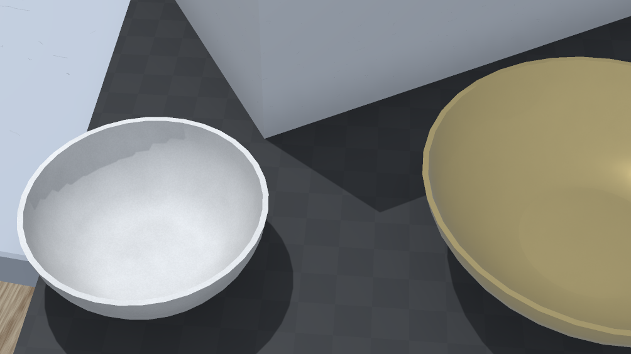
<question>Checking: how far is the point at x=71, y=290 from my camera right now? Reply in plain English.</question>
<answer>Close to 44.8cm.</answer>
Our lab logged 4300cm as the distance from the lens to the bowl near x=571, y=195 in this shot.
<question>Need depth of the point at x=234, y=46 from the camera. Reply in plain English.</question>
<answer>I'd estimate 57.8cm.</answer>
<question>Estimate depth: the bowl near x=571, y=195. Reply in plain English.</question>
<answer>That 4300cm doesn't fit this picture. I'd estimate 54.8cm.</answer>
